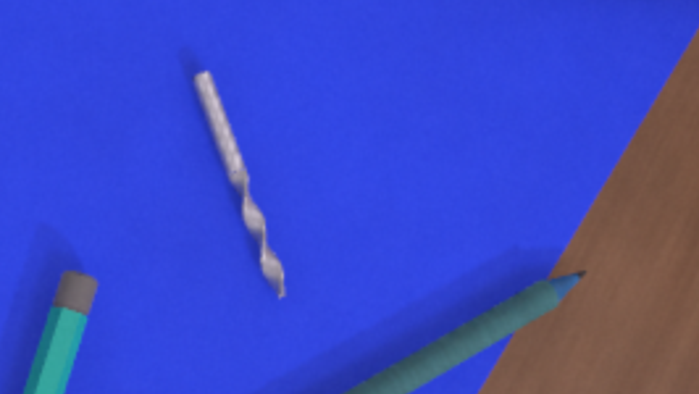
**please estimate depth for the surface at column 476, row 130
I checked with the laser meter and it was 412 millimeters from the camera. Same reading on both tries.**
412 millimeters

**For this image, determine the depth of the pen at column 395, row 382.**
379 millimeters

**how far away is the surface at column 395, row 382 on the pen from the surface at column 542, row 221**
71 millimeters

